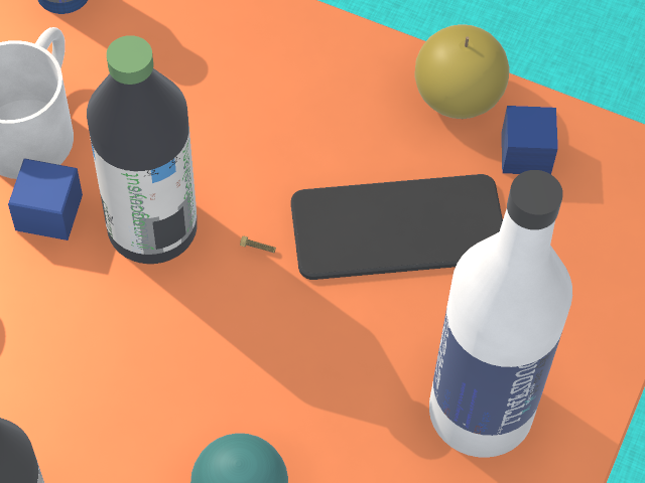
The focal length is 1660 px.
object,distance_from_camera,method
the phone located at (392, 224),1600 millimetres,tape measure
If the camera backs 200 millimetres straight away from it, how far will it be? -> 1800 millimetres
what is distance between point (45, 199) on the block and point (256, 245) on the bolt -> 203 millimetres
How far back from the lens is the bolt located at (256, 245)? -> 1590 millimetres
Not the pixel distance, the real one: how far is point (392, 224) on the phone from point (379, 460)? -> 240 millimetres
